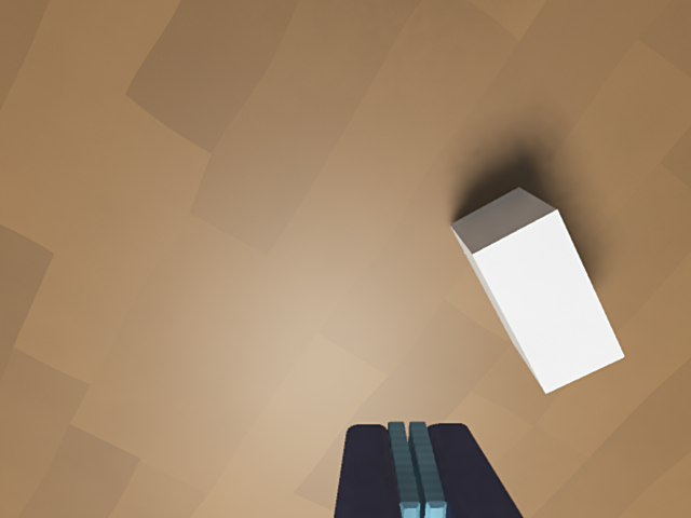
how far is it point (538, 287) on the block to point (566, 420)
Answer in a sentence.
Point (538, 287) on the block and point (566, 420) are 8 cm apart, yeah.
Between point (538, 287) on the block and point (566, 420), the distance is 8 cm.
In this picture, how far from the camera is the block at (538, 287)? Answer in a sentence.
The z-distance from the camera to the block at (538, 287) is 14 cm.
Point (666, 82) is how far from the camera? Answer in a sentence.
Relative to the camera, point (666, 82) sits at a depth of 15.1 cm.
